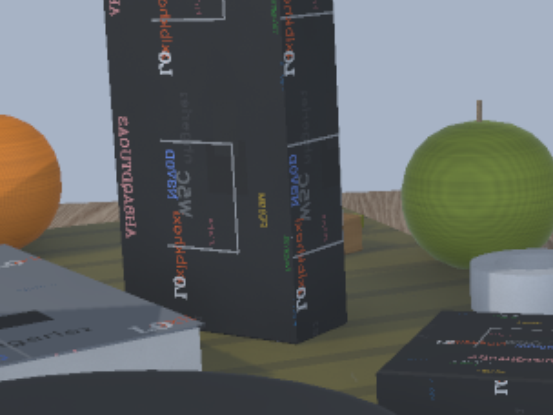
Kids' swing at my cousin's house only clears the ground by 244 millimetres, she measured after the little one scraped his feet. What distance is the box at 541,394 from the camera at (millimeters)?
411 millimetres
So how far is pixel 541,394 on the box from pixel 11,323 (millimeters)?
216 millimetres
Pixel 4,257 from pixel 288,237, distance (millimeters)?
161 millimetres
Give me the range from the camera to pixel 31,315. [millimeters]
549 millimetres
